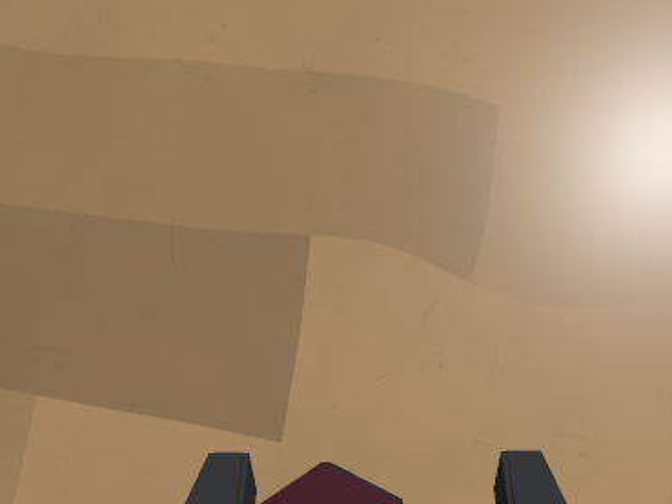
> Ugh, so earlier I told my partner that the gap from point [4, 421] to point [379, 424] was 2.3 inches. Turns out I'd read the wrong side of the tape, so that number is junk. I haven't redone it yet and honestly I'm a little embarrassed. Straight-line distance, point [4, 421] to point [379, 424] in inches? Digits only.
4.2
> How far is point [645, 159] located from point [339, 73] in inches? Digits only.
3.7
